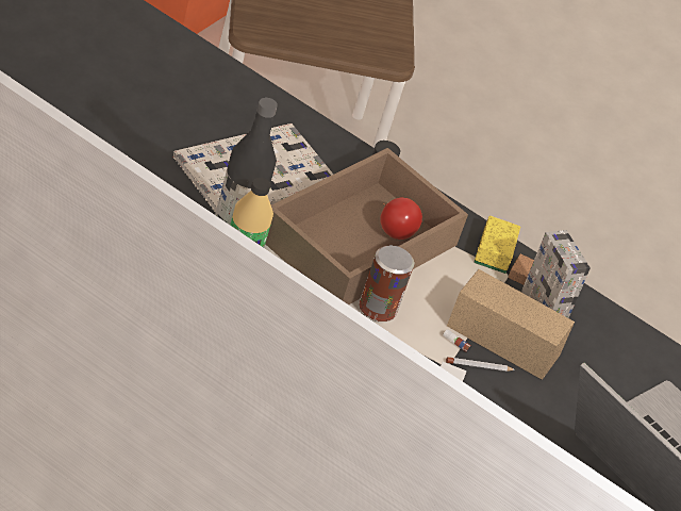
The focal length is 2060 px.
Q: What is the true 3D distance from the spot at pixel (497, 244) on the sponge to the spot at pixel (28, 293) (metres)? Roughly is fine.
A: Roughly 0.9m.
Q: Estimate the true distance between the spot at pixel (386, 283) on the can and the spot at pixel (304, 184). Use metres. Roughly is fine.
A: Roughly 0.3m.
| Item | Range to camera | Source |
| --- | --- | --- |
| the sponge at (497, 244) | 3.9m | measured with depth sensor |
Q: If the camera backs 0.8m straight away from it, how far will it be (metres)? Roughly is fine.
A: 4.7m.
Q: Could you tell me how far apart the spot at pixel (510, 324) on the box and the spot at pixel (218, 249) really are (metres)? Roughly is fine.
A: Roughly 0.7m.
